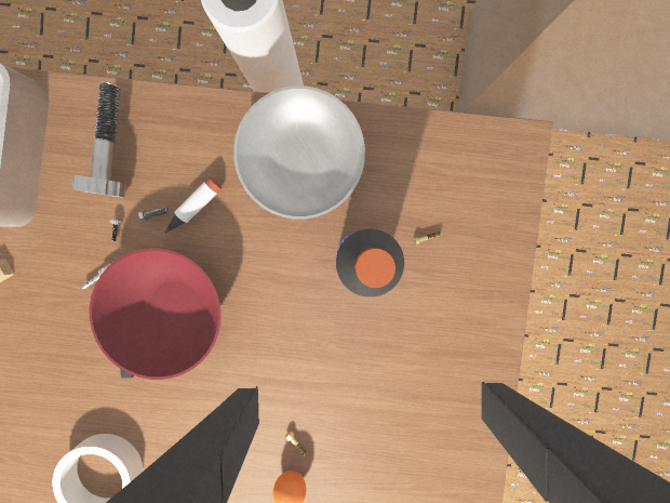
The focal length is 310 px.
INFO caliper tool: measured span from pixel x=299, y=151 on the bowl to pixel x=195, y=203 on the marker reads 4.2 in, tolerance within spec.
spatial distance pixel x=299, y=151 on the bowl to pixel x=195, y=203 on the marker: 4.2 in.
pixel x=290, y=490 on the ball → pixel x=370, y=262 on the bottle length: 9.4 in.
